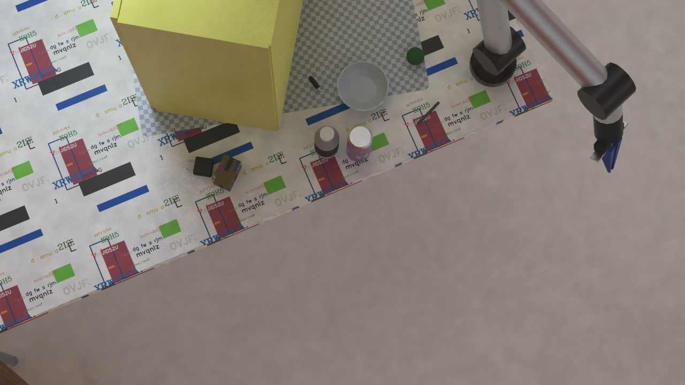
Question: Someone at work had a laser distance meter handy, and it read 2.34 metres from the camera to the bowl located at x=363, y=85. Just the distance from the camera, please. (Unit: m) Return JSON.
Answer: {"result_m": 2.34}

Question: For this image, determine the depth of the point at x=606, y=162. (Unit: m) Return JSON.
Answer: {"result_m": 2.22}

